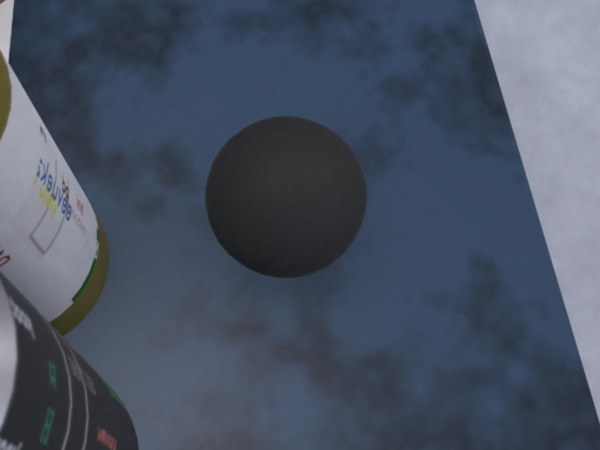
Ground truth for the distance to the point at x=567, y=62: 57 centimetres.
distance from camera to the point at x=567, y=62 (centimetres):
57
